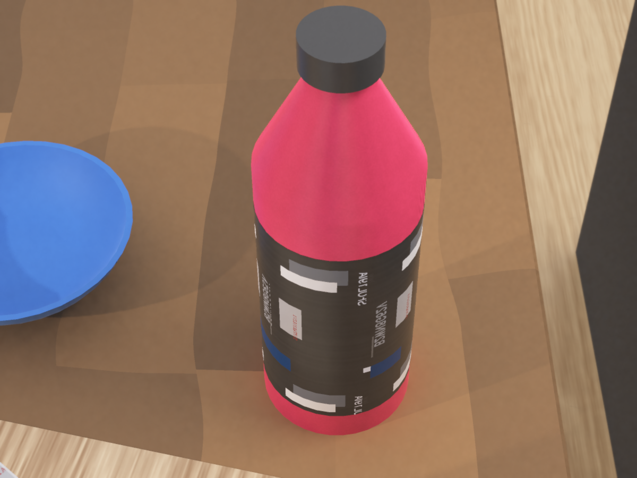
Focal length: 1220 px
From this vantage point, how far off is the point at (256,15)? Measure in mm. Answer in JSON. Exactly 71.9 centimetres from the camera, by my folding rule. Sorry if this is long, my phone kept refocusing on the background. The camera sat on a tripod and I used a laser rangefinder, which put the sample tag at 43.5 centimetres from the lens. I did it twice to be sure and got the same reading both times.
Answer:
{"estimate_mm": 719}
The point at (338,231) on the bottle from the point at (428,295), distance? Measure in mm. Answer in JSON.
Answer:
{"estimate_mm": 159}
